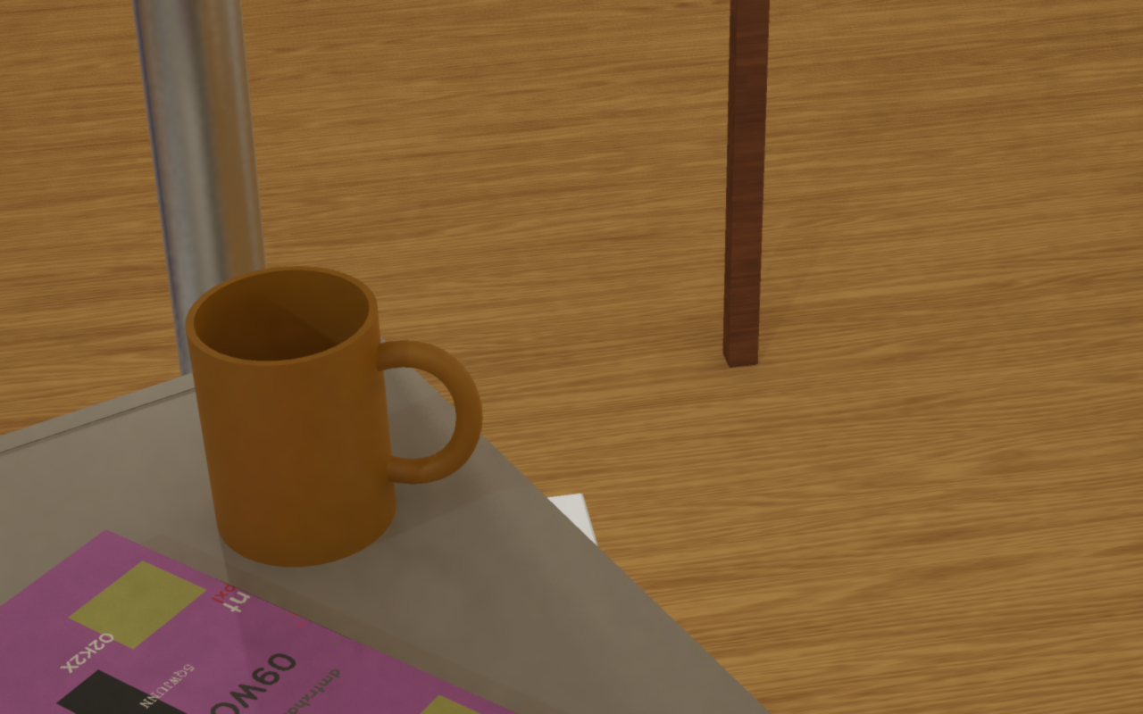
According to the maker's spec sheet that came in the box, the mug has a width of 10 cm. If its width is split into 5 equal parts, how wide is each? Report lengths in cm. 2 cm
